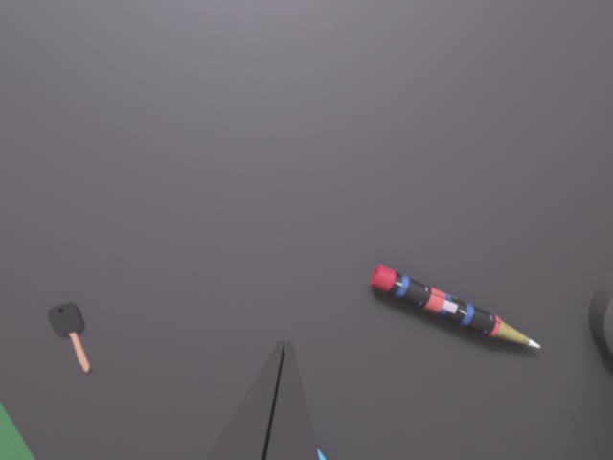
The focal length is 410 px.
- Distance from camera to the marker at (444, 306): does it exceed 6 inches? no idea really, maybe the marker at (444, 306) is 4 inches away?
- Yes
